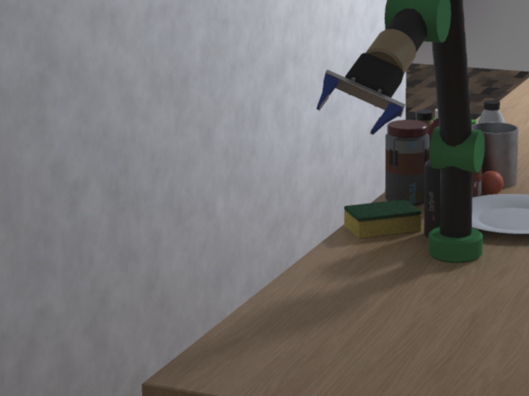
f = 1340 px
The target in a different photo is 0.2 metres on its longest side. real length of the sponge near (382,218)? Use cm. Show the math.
Distance from the camera ≈ 212.9 cm
Endpoints: (344, 223), (420, 214)
Apparent span = √((420 − 344)² + (223 − 214)²) = 77 px
Real span = distance from the camera × apparent span / focal length = 212.9 × 77 / 1340 = 12.2 cm
